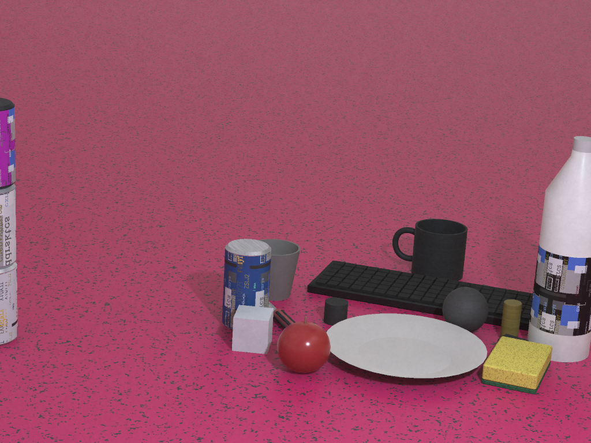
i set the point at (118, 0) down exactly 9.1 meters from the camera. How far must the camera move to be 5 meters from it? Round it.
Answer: 4.1 meters
